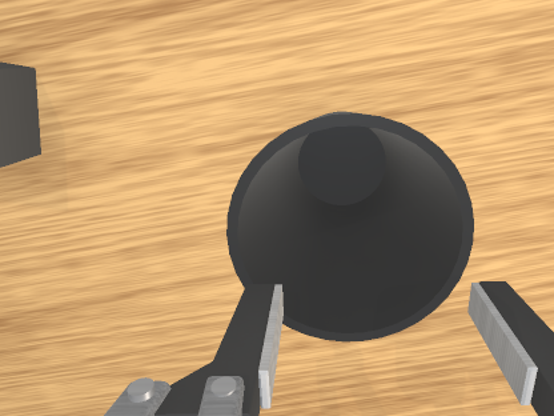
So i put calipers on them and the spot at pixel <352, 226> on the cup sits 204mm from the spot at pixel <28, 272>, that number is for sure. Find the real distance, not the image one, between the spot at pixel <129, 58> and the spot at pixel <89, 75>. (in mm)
24mm
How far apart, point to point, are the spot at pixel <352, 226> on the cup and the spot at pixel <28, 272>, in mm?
204mm
